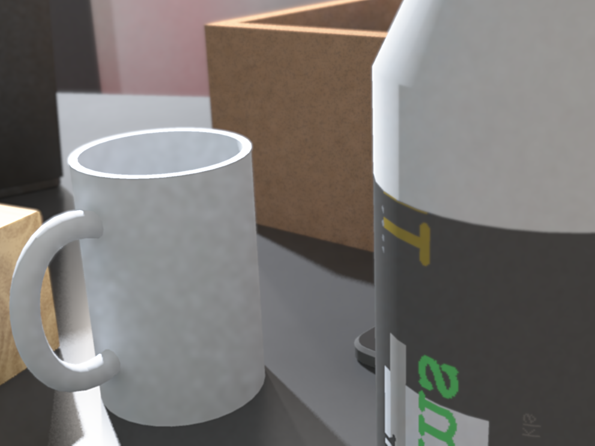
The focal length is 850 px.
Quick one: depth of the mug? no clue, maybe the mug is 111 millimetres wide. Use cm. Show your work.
True span ≈ 9.2 cm
Endpoints: (11, 287), (258, 272)
Span in pixels = sqrt((258 - 11)^2 + (287 - 272)^2) = 247 px
Distance from the camera = focal length * true span / span in pixels = 850 * 9.2 / 247 = 31.7 cm
